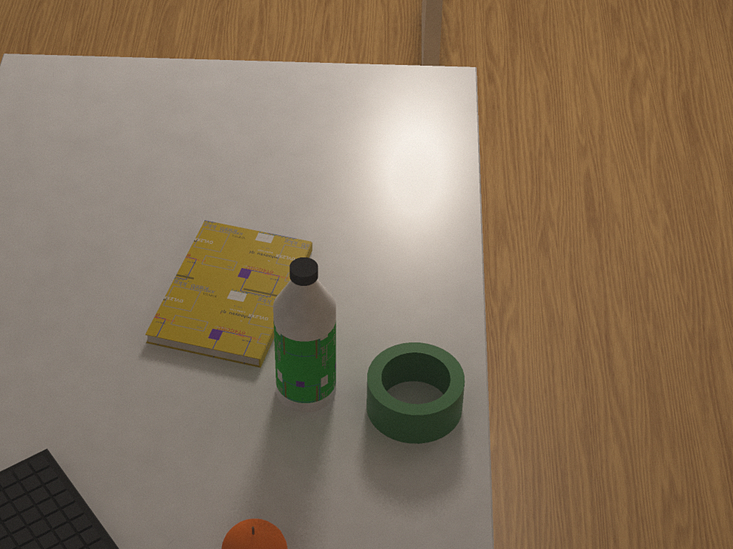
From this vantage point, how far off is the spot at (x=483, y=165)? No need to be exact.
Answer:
3.1m
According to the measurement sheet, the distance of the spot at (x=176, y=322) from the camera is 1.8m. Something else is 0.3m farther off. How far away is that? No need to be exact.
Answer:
2.1m
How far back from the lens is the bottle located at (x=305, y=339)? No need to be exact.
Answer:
1.6m
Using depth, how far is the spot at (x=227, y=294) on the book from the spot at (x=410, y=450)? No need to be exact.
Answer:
0.3m
